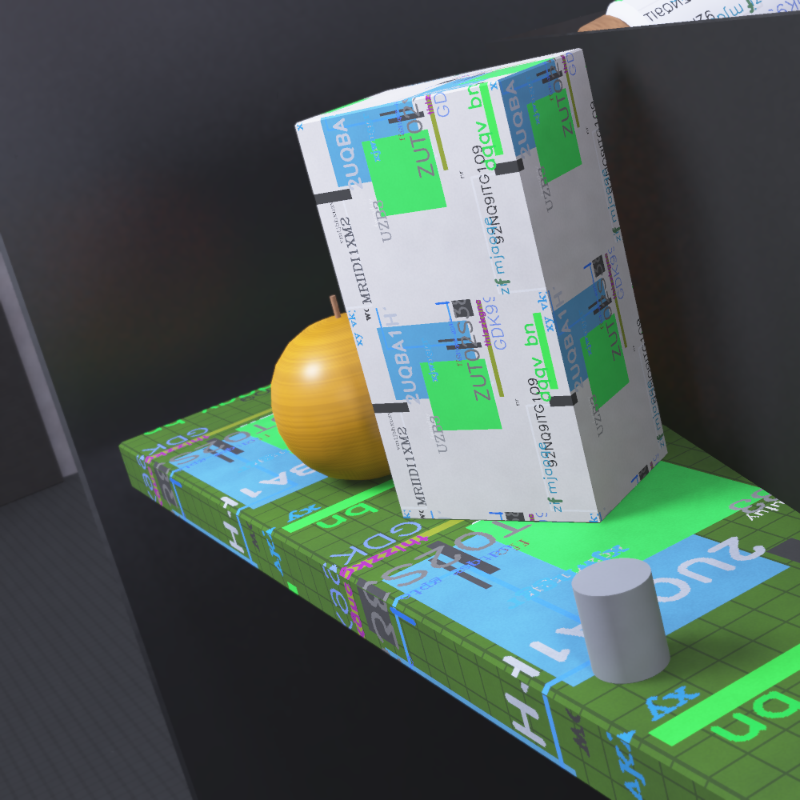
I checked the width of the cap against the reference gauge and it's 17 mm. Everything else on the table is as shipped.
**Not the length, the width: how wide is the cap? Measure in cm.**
1.7 centimetres.

